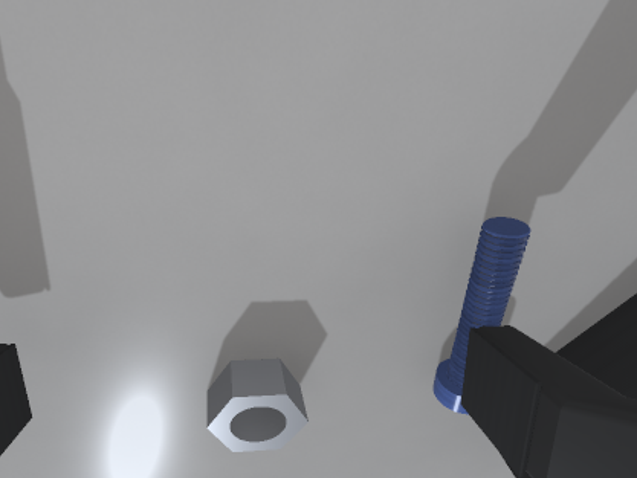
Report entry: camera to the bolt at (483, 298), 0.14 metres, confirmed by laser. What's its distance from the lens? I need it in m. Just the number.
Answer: 0.14
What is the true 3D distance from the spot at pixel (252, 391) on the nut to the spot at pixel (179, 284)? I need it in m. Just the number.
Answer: 0.047
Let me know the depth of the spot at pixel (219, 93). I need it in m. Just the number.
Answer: 0.102
